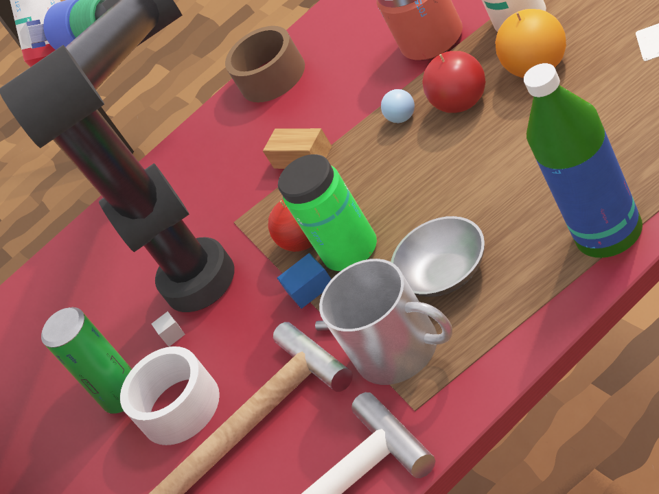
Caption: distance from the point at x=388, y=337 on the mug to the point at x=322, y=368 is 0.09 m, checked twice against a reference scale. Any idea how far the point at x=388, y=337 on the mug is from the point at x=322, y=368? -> 0.09 m
